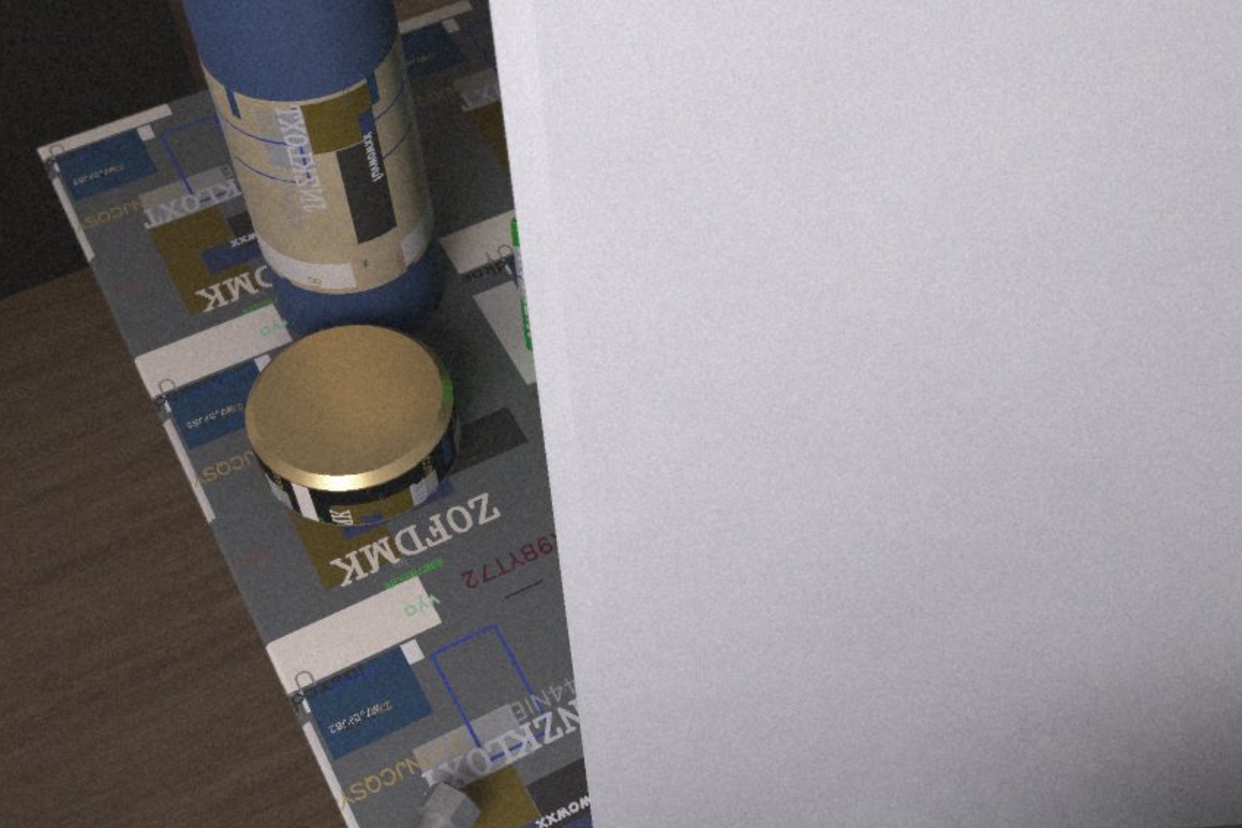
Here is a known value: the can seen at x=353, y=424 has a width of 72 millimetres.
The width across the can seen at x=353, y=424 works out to 72 millimetres.
